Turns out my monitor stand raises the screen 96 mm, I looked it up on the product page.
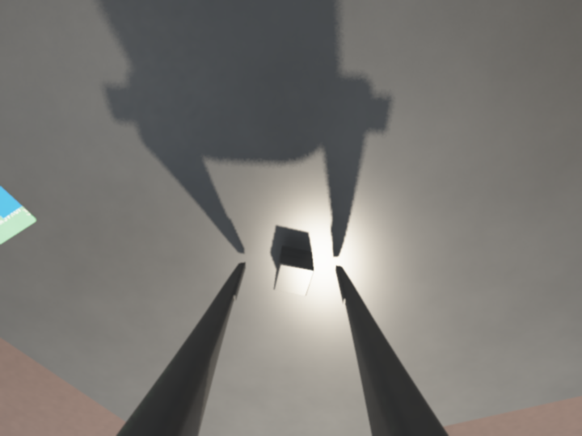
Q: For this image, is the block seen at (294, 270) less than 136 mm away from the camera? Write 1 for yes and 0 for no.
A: 0
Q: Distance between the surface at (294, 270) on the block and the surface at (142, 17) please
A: 169 mm
